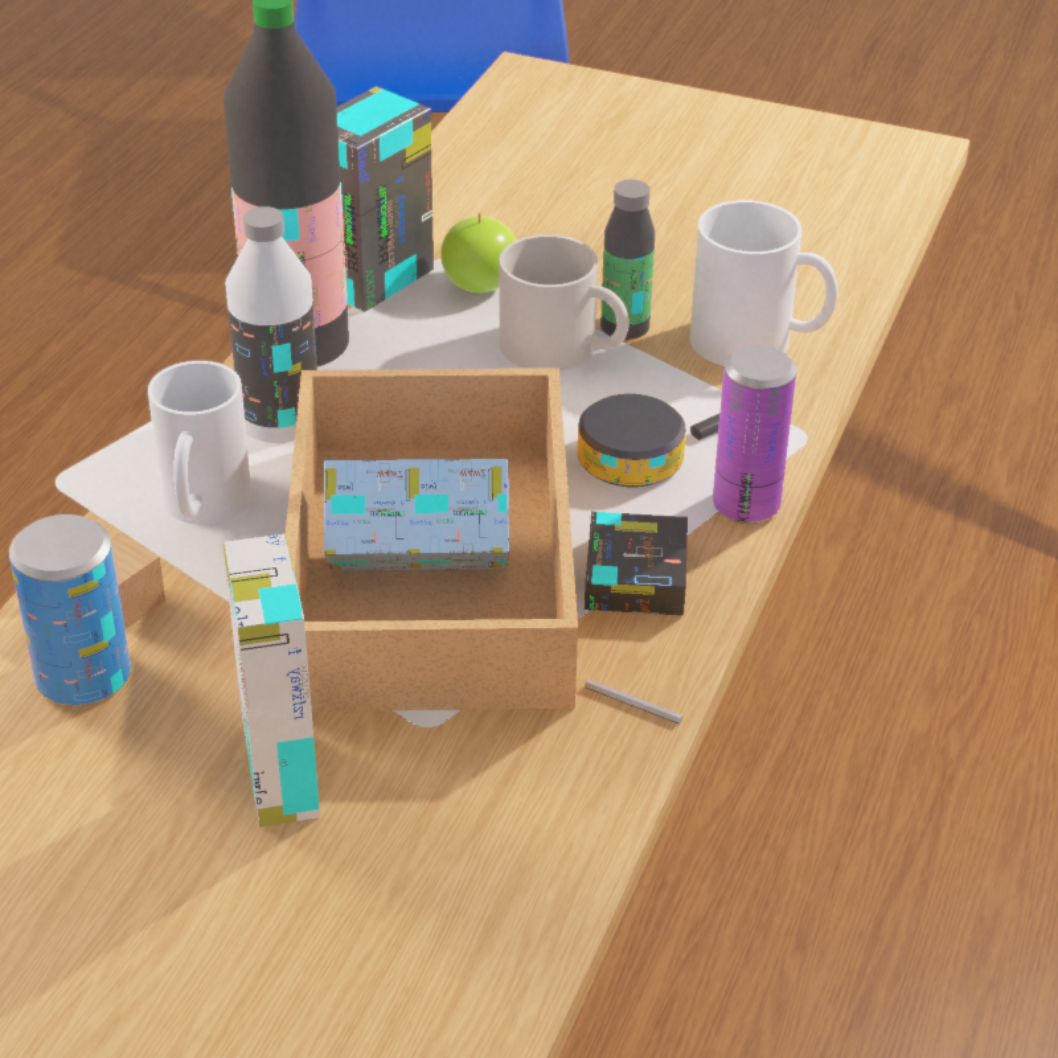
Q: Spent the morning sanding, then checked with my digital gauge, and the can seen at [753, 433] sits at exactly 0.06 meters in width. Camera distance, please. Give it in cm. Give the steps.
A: Actual size = 6.0 cm (from the question)
Edge pixels: (718, 430), (789, 438)
Size in pixels = √((789 − 718)² + (438 − 430)²) = 71 px
Focal length ≈ 1990 px
Depth = focal length × actual size ÷ size in pixels = 1990 × 6.0 ÷ 71 = 168.2 cm
